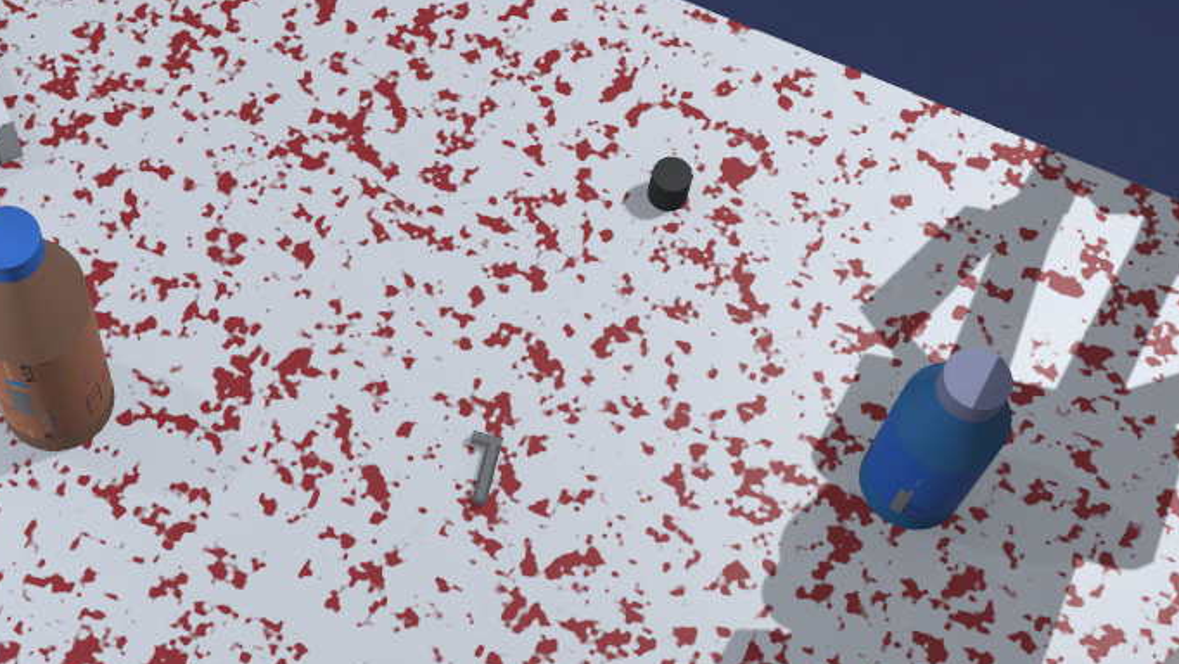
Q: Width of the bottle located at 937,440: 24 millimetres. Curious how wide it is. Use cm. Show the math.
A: Real size: about 2.4 cm (your figure)
No estimate is needed, so the answer is 2.4 cm.
